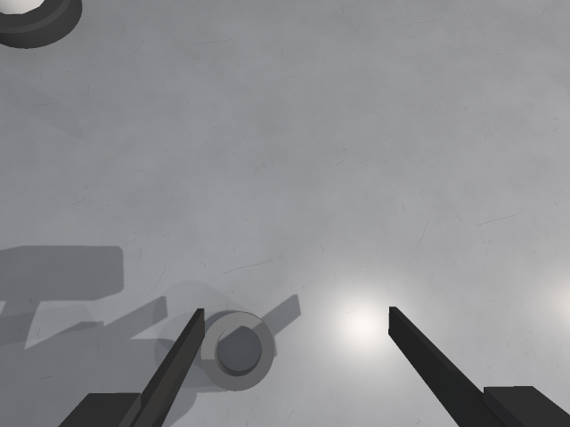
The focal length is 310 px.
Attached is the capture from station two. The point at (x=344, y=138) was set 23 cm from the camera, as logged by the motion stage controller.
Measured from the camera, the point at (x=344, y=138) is 23 cm away.
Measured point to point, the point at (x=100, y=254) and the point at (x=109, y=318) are 3.9 cm apart.
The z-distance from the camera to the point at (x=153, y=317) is 18.6 cm.
